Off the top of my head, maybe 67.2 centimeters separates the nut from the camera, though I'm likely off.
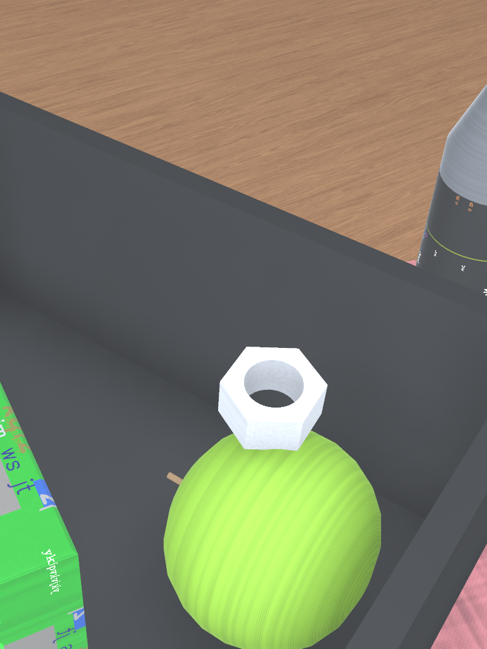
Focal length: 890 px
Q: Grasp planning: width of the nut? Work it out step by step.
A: Distance from the camera ≈ 30.7 cm
Edges: (219, 396), (323, 400)
Apparent span = √((323 - 219)² + (400 - 396)²) = 104 px
Actual span = distance from the camera × apparent span / focal length = 30.7 × 104 / 890 = 3.6 cm
